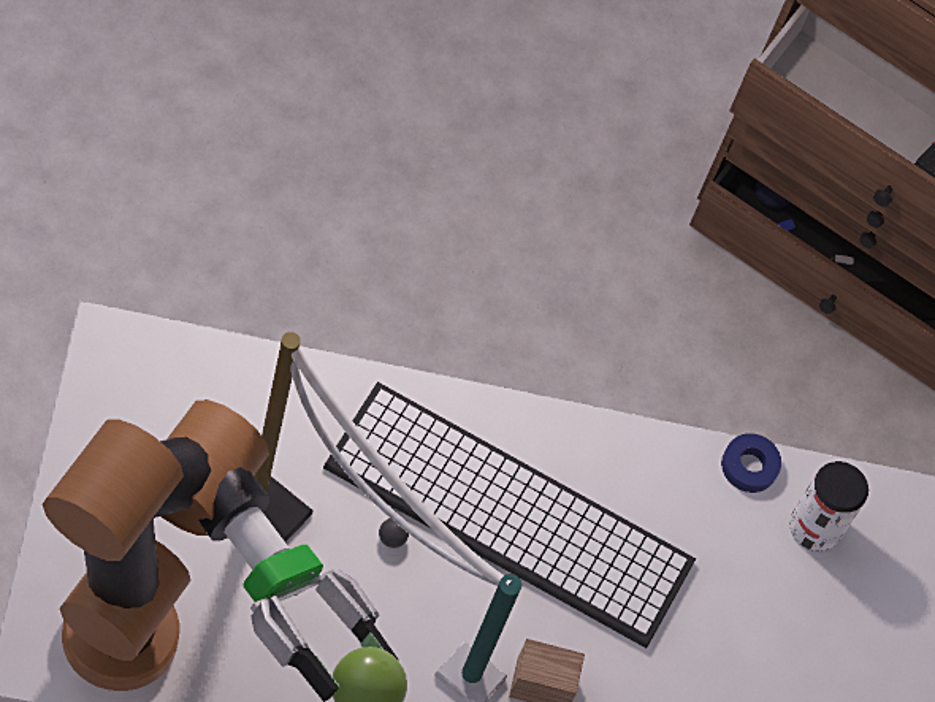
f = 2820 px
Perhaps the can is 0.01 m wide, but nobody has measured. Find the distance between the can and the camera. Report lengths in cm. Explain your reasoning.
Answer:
Actual span: about 6.5 cm
Edge pixels: (805, 491), (852, 521)
Apparent span = sqrt((852 - 805)^2 + (521 - 491)^2) = 56 px
Distance from the camera = focal length * actual span / apparent span = 2820 * 6.5 / 56 = 327.3 cm
